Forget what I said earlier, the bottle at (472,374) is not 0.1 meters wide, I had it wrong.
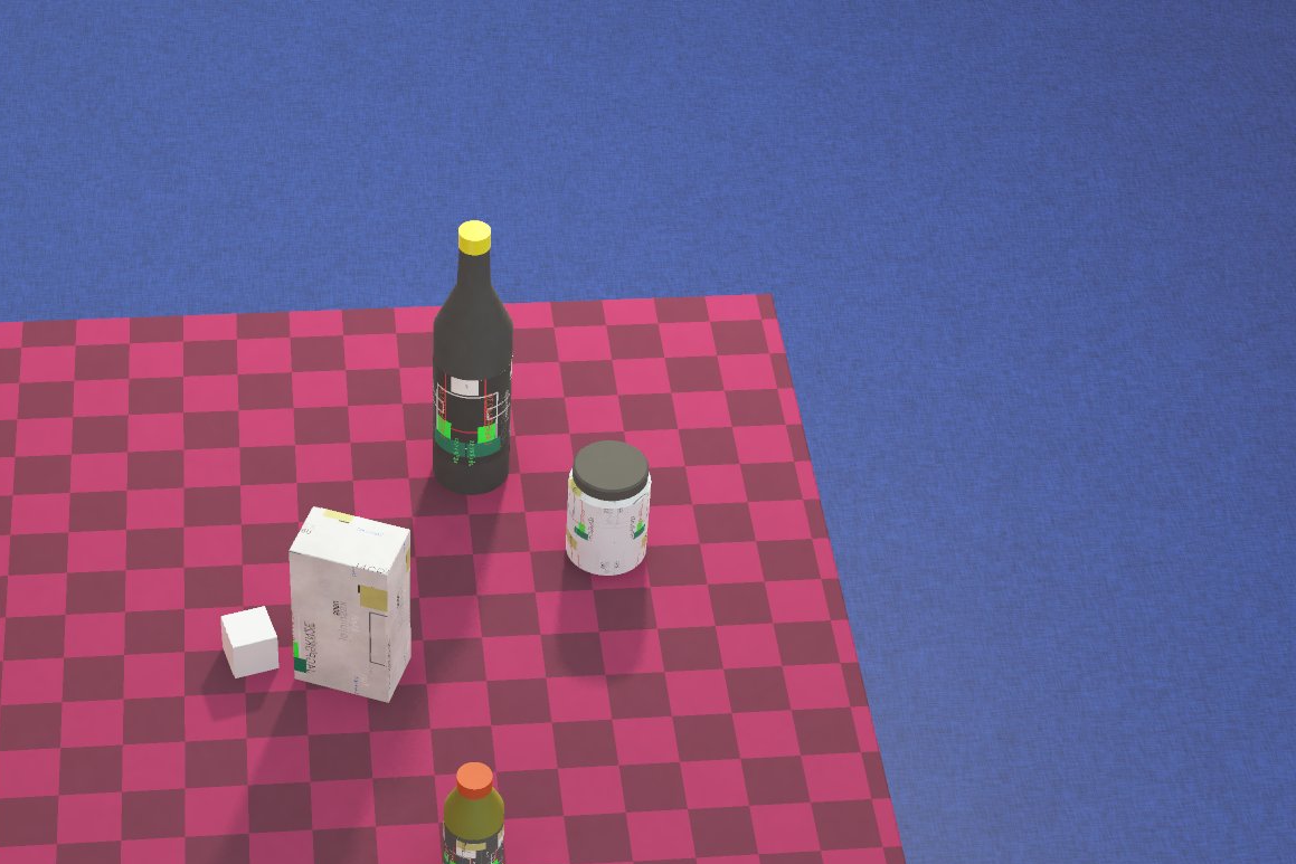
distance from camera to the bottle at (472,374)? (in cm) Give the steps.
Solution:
Physical span ≈ 7.4 cm
Endpoints: (433, 357), (511, 357)
Span in the image = 511 − 433 = 78 px
Focal length ≈ 2860 px
Depth = focal length × physical span / span in the image = 2860 × 7.4 / 78 = 271.3 cm
